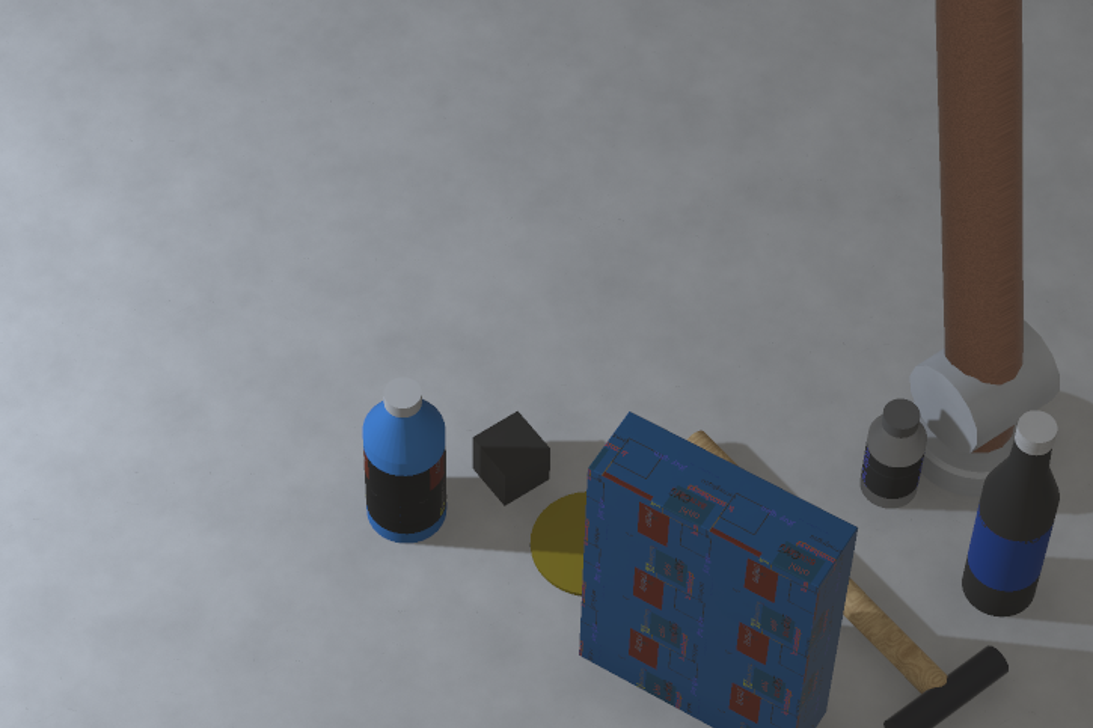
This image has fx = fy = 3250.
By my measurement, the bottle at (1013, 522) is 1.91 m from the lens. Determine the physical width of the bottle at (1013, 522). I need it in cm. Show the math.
Distance from the camera ~ 191.0 cm (given)
Edge pixels: (978, 503), (1053, 522)
Span in pixels = sqrt((1053 - 978)**2 + (522 - 503)**2) = 77 px
Physical span = distance from the camera * span in pixels / focal length = 191.0 * 77 / 3250 = 4.5 cm
